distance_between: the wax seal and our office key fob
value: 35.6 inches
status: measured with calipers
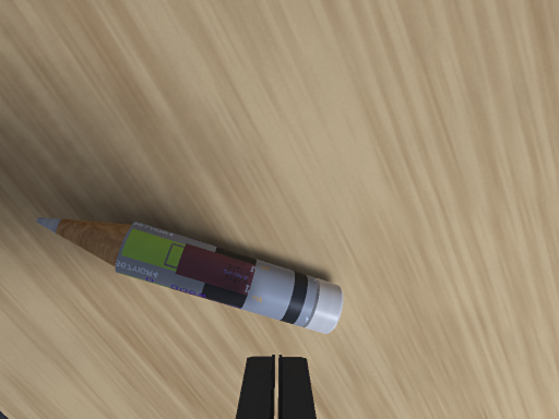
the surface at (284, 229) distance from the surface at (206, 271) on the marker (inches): 1.1
